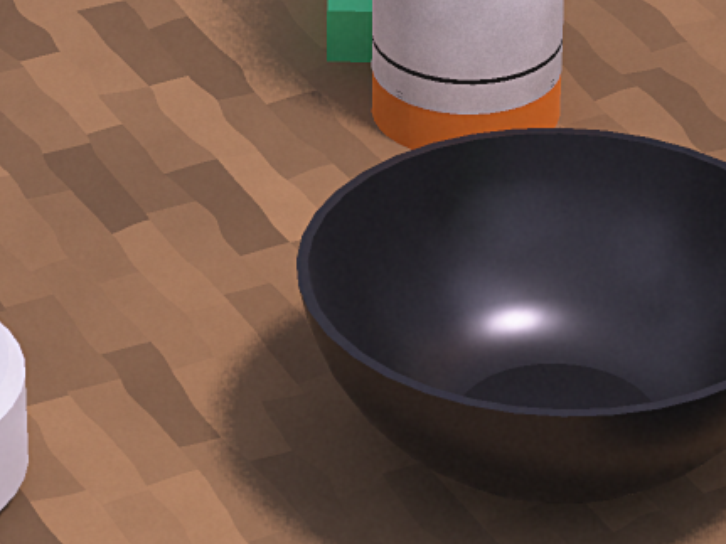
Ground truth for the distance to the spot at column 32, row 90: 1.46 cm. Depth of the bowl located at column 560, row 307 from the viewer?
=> 1.35 metres
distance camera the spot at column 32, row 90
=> I think there's been a mix-up: it looks like 1.46 metres, not 1.46 cm.
